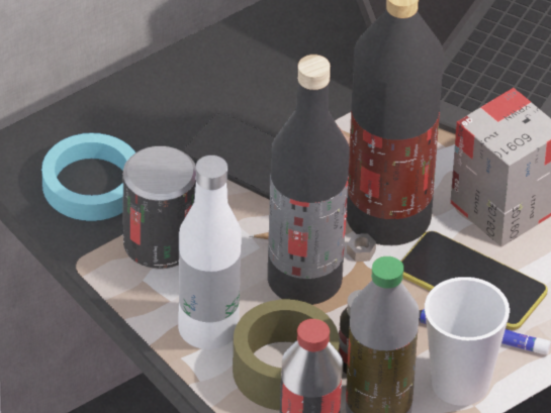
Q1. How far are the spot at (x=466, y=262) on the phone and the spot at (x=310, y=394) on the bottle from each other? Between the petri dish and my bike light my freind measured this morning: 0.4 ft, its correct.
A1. Around 1 ft.

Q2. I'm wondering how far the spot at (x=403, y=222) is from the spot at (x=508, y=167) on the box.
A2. Around 0.4 ft.

